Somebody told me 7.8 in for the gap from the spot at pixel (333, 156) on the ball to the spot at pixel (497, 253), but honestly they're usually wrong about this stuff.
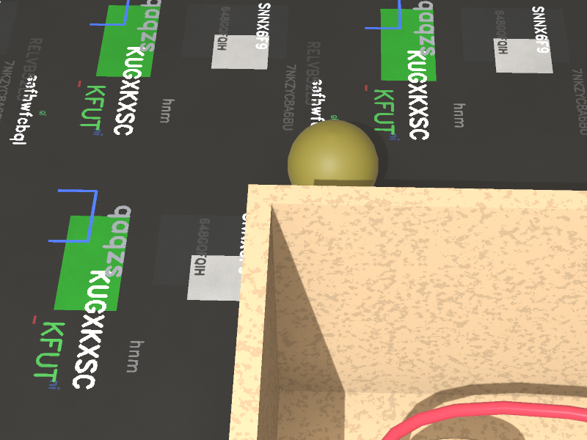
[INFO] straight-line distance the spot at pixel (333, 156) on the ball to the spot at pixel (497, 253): 7 in
